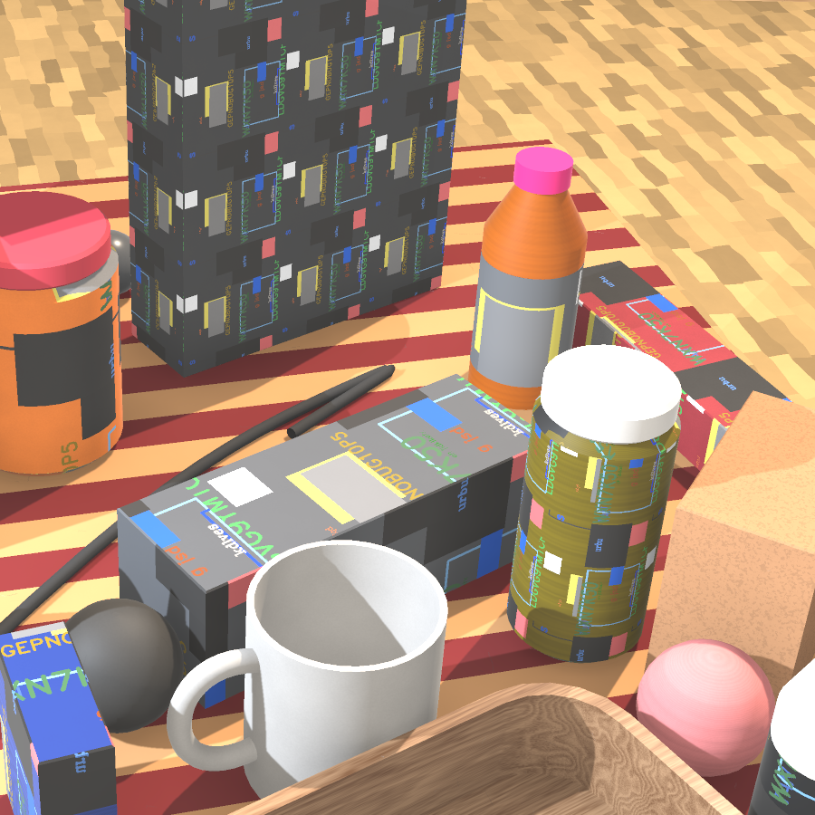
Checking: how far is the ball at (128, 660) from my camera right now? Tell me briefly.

Along the camera's viewing axis, the ball at (128, 660) is 71.2 cm out.

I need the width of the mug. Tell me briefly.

The span of the mug from edge to edge is 8.3 cm.

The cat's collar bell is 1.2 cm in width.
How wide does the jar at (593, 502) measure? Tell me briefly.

The jar at (593, 502) measures 6.1 cm across.

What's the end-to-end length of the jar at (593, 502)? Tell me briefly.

The overall length of the jar at (593, 502) works out to 14.5 cm.

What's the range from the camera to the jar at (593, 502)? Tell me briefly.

The depth of the jar at (593, 502) is 73.2 cm.

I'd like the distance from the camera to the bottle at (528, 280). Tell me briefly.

The bottle at (528, 280) is at a depth of 91.4 cm.

